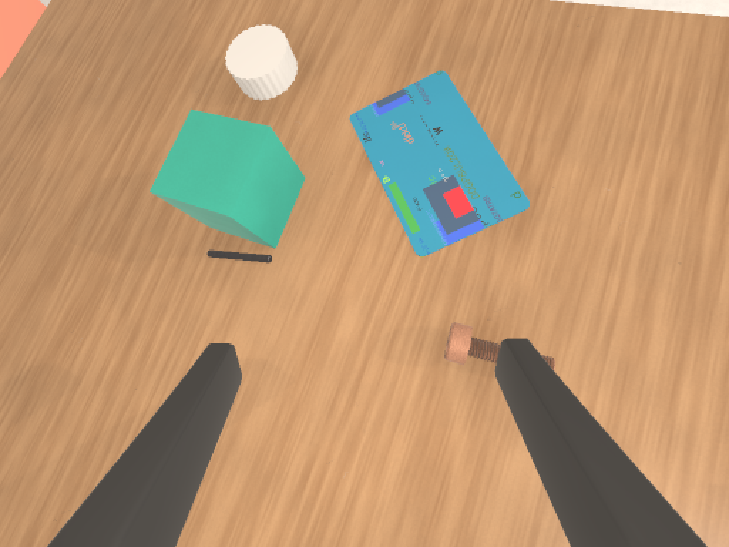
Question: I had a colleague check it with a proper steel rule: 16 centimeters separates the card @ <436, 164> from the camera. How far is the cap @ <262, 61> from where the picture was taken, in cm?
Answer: 18 centimeters.

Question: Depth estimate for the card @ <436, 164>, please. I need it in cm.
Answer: 16 centimeters.

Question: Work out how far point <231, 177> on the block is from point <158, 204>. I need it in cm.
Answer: 8 centimeters.

